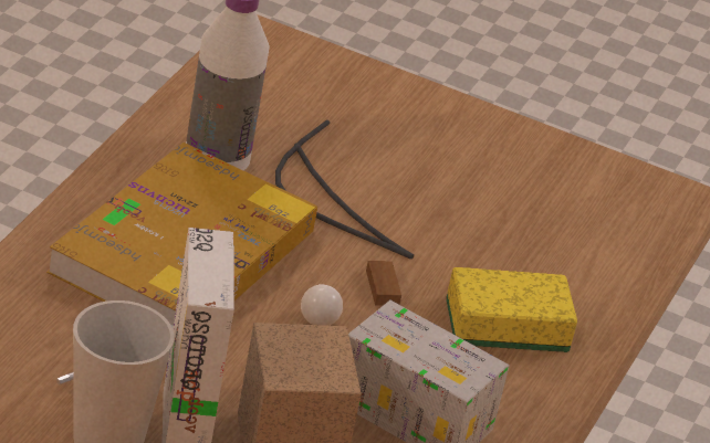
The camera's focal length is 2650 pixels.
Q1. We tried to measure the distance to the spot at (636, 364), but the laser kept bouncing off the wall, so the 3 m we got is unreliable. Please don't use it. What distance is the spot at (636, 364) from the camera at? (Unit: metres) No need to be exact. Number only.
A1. 3.7

